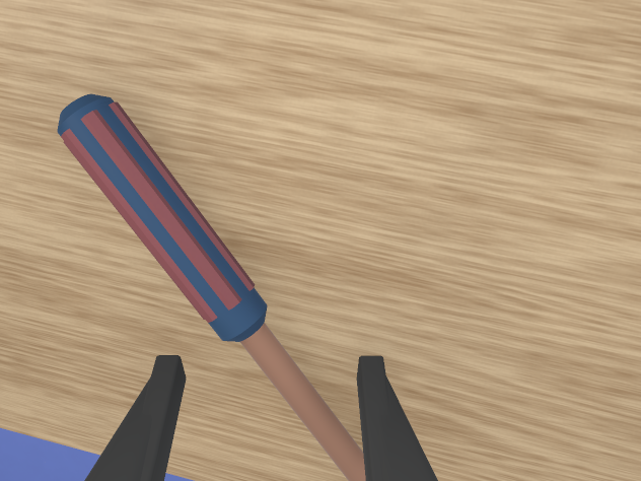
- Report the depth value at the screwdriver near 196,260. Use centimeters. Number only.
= 12.4
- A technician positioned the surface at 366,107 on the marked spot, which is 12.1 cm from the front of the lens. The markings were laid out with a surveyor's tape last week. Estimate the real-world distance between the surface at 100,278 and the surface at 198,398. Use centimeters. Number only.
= 4.9
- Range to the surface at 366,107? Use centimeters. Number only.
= 12.1
